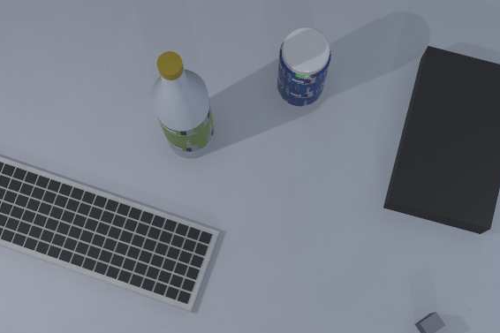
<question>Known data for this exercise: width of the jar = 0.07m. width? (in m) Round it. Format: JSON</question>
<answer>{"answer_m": 0.07}</answer>
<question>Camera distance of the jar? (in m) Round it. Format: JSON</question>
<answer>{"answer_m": 1.06}</answer>
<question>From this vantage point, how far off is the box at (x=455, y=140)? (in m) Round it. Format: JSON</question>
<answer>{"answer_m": 1.13}</answer>
